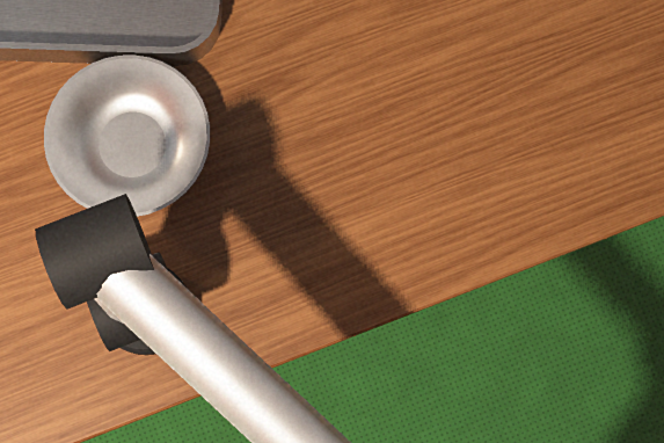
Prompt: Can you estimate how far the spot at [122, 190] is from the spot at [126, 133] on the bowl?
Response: From the spot at [126, 133] on the bowl to the spot at [122, 190] it is 5.5 cm.

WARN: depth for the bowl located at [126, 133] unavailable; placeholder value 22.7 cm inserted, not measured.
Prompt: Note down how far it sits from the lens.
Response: Seen from the camera, the bowl located at [126, 133] lies at a depth of 108.2 cm.

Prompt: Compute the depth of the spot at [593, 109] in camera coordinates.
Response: The camera sees the spot at [593, 109] at a depth of 111 cm.

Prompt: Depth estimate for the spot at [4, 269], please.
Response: In camera coordinates, the spot at [4, 269] has a depth of 106.2 cm.

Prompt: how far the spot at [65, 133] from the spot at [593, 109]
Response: The straight-line distance between the spot at [65, 133] and the spot at [593, 109] is 49.6 cm.

